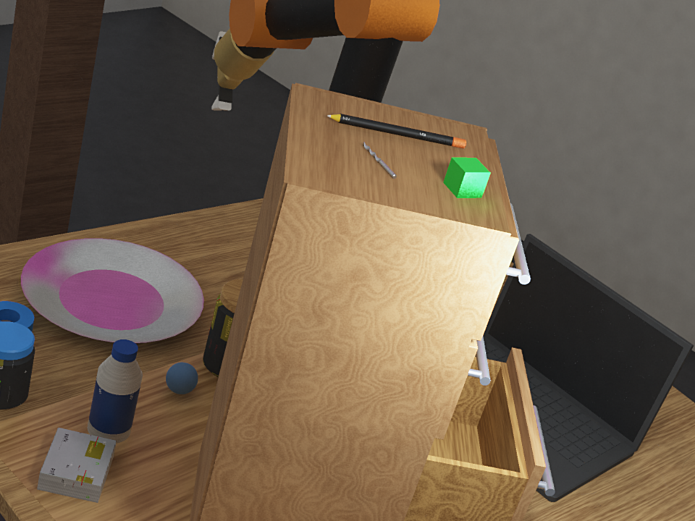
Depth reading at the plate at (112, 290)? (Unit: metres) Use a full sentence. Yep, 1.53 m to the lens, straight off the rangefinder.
The z-distance from the camera to the plate at (112, 290) is 1.53 m.
